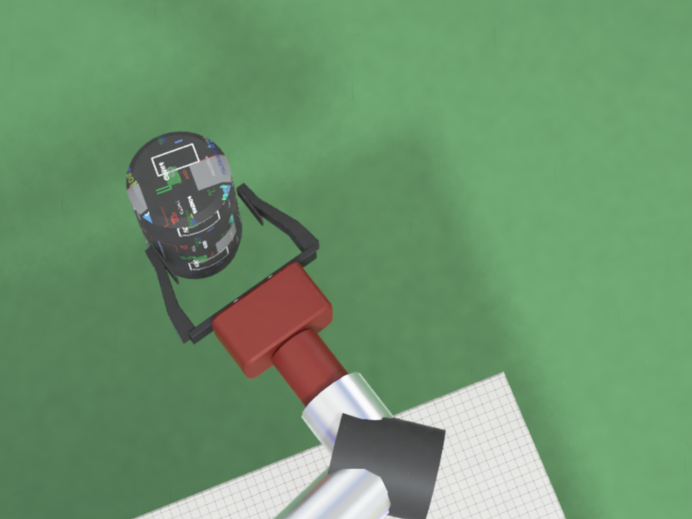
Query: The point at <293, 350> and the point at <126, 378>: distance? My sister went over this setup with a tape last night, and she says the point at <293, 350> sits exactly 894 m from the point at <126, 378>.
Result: Roughly 894 millimetres. The 894 m figure must have the wrong number or unit.
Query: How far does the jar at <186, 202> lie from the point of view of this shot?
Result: About 1187 millimetres from the camera.
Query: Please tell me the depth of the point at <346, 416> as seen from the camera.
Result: It's 1165 millimetres away.
